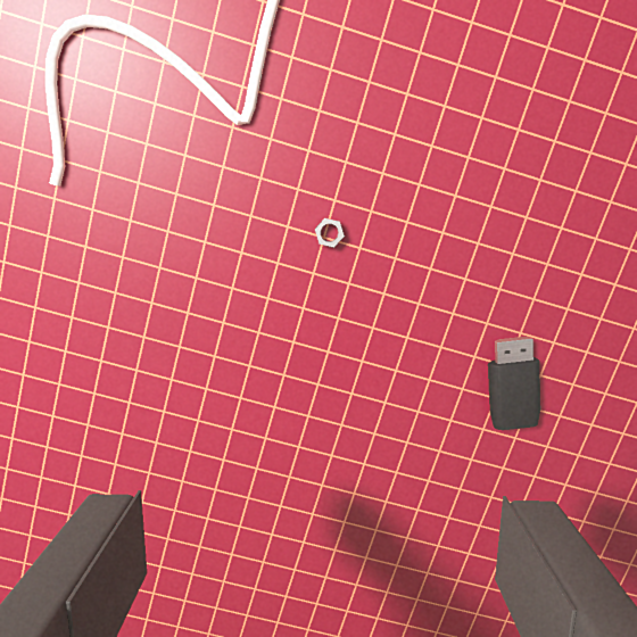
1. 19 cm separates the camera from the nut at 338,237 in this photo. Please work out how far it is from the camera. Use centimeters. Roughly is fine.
19 cm
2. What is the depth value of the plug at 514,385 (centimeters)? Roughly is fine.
about 20 cm
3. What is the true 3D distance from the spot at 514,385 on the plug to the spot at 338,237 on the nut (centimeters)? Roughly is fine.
about 9 cm
